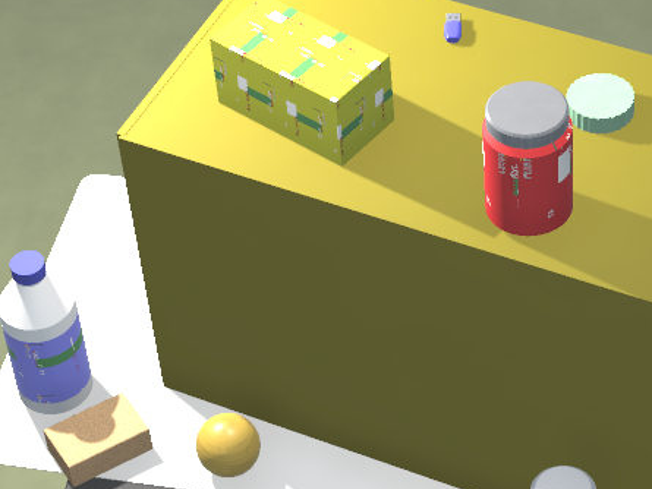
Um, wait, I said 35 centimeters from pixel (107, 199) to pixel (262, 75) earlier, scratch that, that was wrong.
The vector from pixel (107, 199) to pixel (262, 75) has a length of 48 centimeters.
